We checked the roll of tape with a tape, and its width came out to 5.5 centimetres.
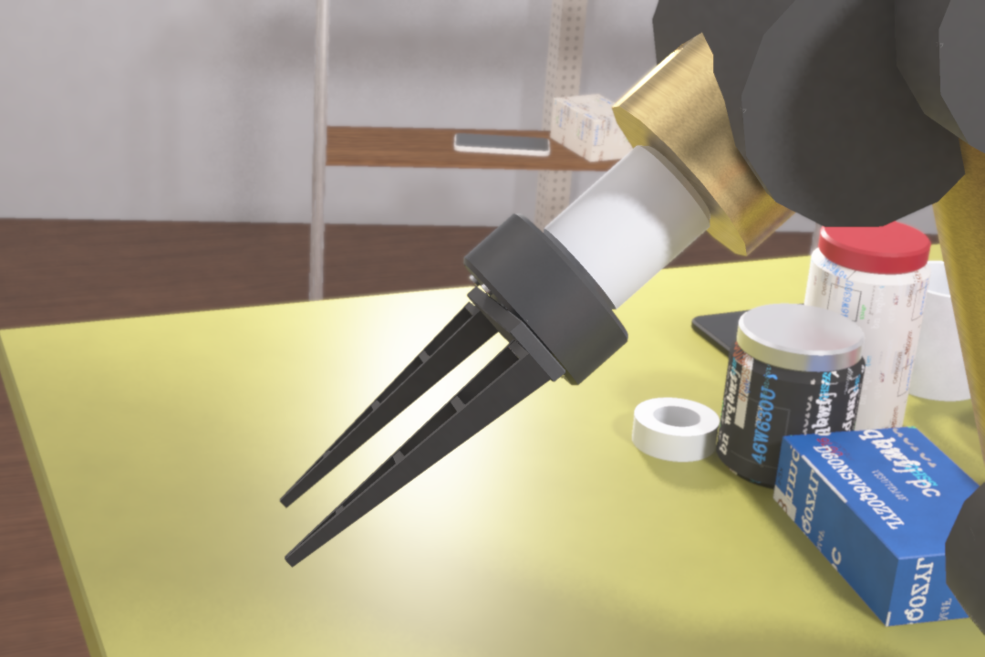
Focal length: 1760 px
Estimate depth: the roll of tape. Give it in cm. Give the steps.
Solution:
Physical size ~ 5.5 cm (from the question)
Edge pixels: (633, 424), (717, 435)
Apparent size = sqrt((717 - 633)**2 + (435 - 424)**2) = 85 px
Depth = focal length * physical size / apparent size = 1760 * 5.5 / 85 = 113.9 cm
